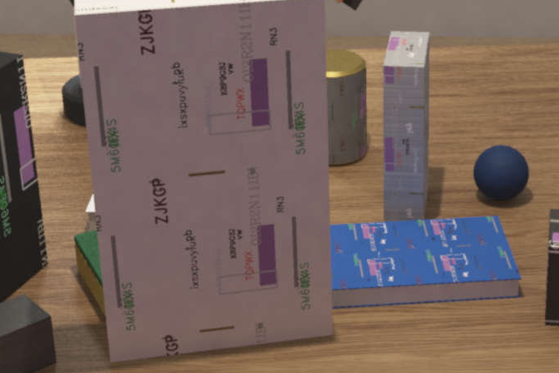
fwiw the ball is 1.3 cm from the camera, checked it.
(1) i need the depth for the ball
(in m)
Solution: About 1.3 m, going by the photo. Is 1.3 cm a typo?
